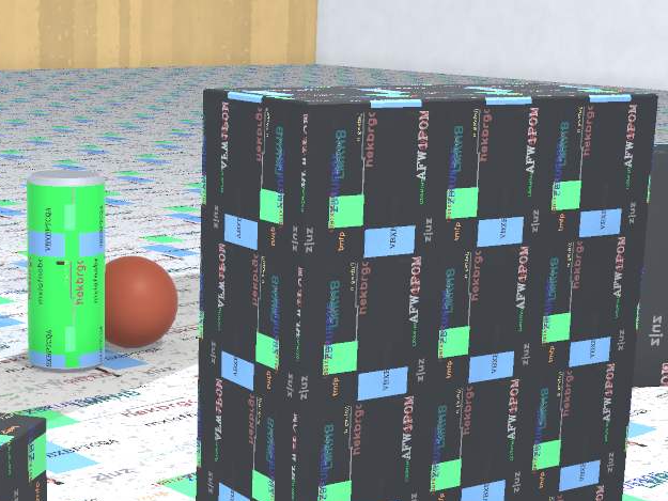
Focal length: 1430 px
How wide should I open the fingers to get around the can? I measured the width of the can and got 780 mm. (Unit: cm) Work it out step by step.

780 mm can't be right, so I'll go by the picture.
Depth ≈ 96.9 cm
Opposite edges: (28, 271), (104, 271)
Apparent size = 104 − 28 = 76 px
Physical size = depth × apparent size ÷ focal length = 96.9 × 76 ÷ 1430 = 5.1 cm
